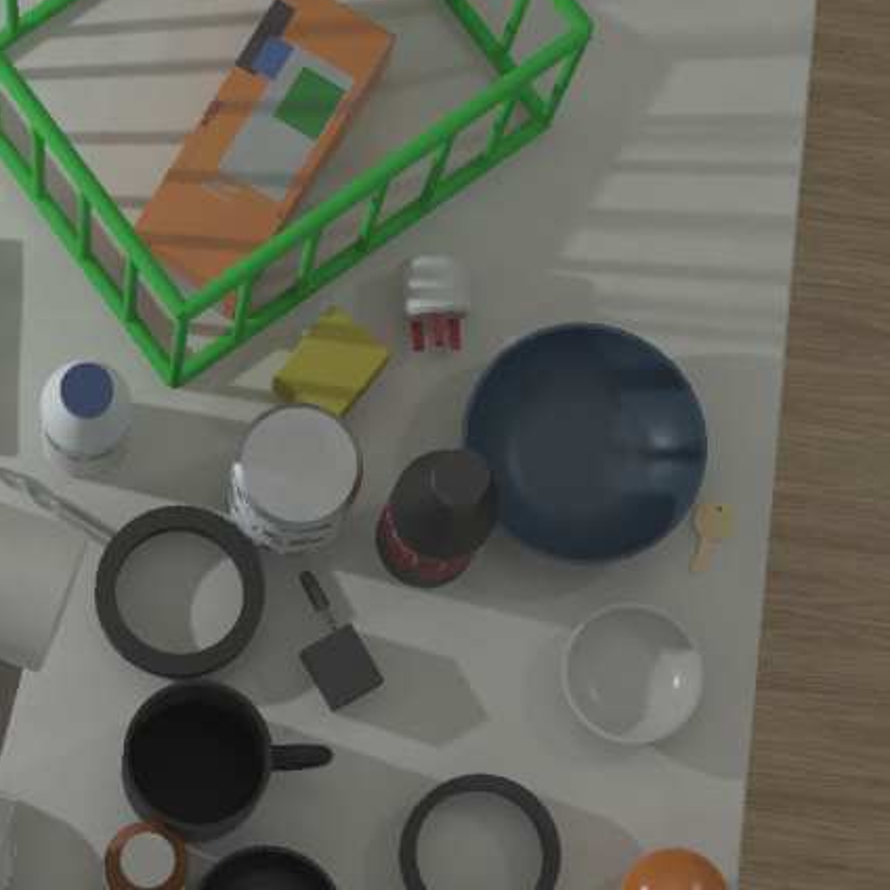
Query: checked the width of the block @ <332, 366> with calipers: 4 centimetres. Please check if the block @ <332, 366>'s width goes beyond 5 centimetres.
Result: no
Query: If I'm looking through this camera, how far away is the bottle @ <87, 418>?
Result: roughly 188 centimetres
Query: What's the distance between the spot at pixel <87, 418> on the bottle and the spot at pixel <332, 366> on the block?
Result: roughly 15 centimetres
